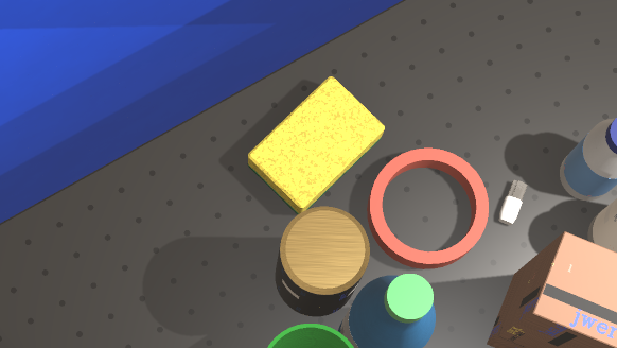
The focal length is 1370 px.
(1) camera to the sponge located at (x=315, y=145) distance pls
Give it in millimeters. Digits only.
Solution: 1114
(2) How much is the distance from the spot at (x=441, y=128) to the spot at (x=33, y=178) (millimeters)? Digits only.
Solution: 690
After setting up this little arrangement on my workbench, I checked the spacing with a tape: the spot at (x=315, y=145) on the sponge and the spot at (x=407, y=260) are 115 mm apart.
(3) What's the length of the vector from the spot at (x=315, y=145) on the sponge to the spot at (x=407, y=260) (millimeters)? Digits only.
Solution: 115
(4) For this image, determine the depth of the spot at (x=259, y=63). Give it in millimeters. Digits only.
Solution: 1716
